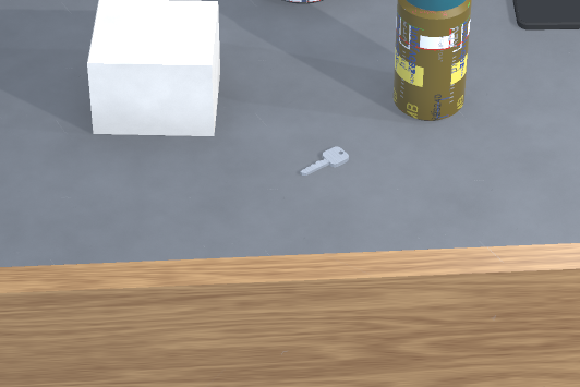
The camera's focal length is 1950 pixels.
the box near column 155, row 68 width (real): 12 centimetres
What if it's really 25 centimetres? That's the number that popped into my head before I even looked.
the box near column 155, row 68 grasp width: 12 centimetres
